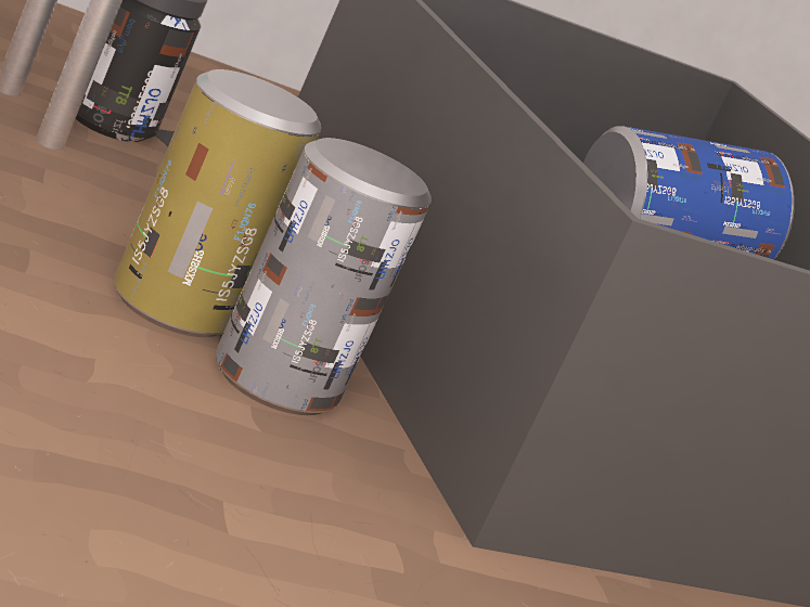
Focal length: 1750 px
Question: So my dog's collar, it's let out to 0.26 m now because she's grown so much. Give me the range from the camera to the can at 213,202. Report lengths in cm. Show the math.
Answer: Actual size ≈ 6.1 cm
Edge pixels: (155, 180), (269, 227)
Apparent size = √((269 - 155)² + (227 - 180)²) = 123 px
Depth = focal length × actual size / apparent size = 1750 × 6.1 / 123 = 86.8 cm
